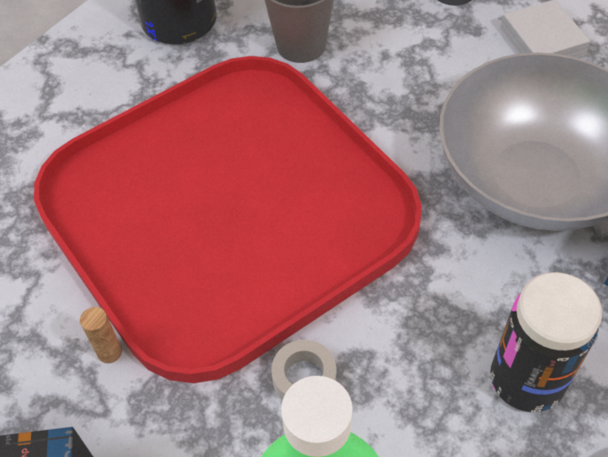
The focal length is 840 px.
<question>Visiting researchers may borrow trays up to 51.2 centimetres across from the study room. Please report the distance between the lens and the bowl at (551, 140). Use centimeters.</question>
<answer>It's roughly 81.7 cm from the lens.</answer>
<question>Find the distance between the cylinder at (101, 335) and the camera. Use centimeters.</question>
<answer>Roughly 65.9 cm from the viewpoint.</answer>
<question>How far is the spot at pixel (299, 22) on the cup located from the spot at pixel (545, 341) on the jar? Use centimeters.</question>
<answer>It's about 42.4 cm.</answer>
